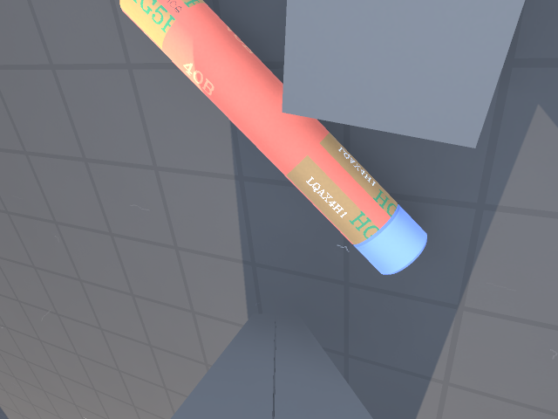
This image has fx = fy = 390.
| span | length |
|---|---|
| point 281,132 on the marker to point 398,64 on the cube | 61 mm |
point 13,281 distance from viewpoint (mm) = 367
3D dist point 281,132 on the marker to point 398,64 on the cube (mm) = 61
